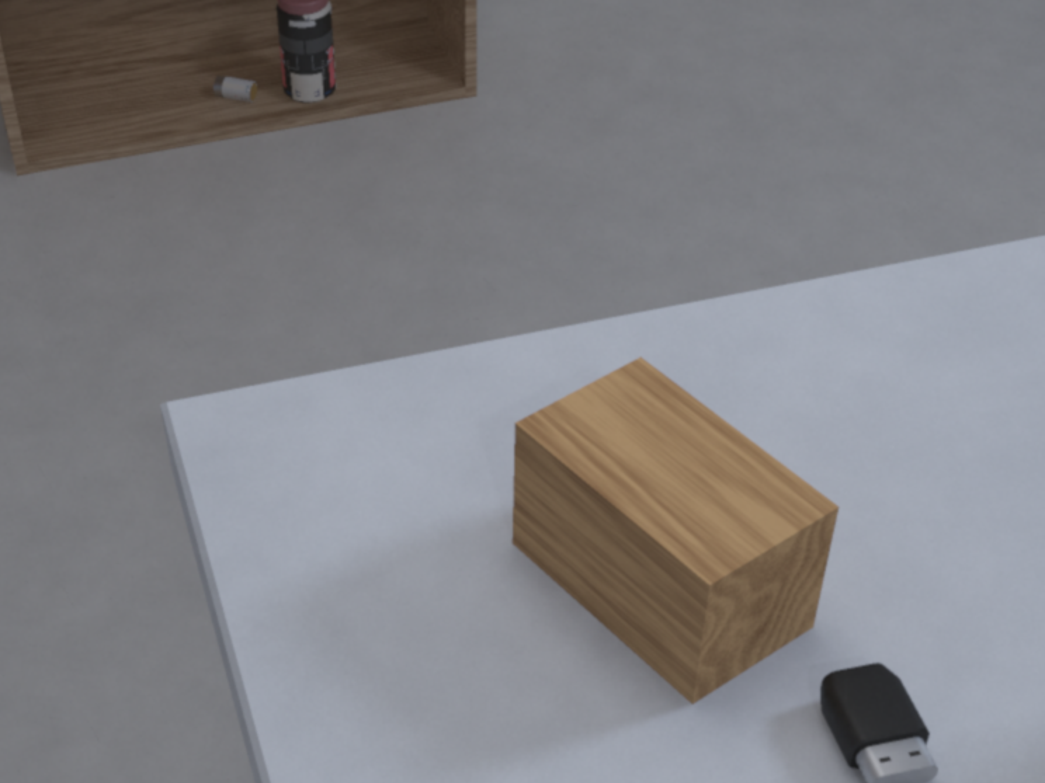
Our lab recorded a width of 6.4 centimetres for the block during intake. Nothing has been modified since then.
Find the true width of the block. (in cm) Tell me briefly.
Edge to edge, the block spans 6.4 centimetres.
